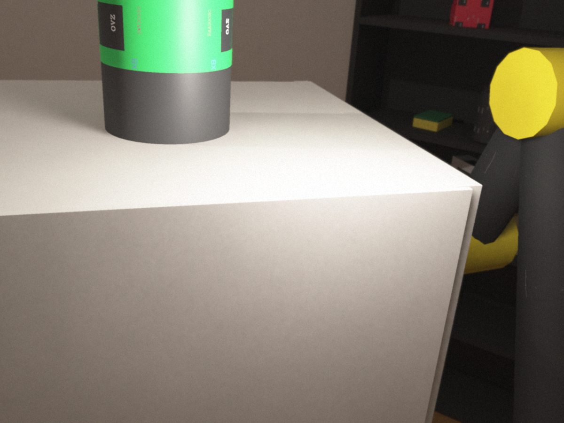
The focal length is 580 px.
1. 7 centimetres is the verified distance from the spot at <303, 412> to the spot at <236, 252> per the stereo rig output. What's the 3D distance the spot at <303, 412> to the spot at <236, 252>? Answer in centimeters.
7 centimetres
